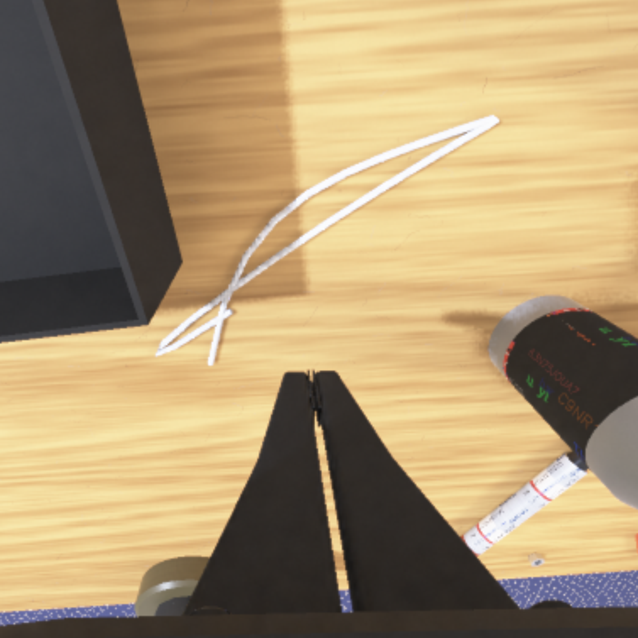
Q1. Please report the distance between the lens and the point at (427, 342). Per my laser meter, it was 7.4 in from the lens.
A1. 7.4 in from the camera.

